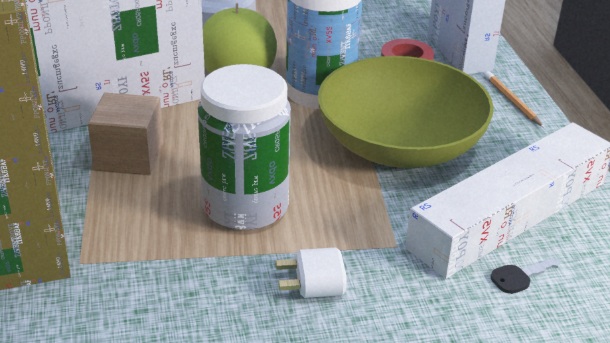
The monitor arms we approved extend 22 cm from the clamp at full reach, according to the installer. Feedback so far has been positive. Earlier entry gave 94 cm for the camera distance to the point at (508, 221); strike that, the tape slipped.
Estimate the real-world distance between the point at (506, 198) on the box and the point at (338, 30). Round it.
23 cm
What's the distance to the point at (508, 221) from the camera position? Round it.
71 cm
